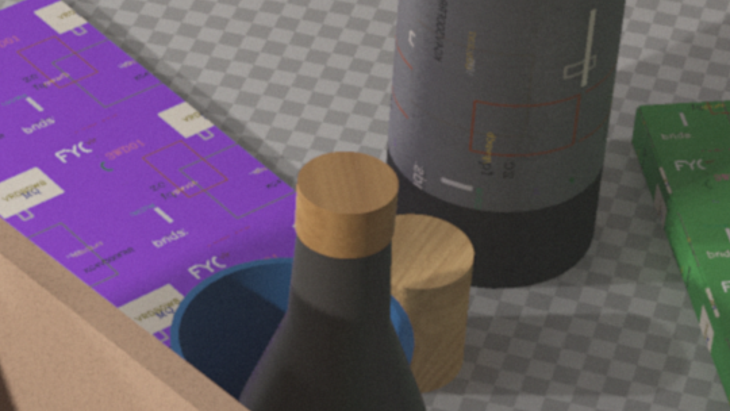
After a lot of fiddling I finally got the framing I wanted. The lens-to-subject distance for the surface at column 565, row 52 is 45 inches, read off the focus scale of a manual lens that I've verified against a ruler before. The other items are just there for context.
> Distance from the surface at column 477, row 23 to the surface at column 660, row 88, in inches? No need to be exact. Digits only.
8
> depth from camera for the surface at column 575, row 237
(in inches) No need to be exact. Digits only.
48
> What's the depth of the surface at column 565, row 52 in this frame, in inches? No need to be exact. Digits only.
45
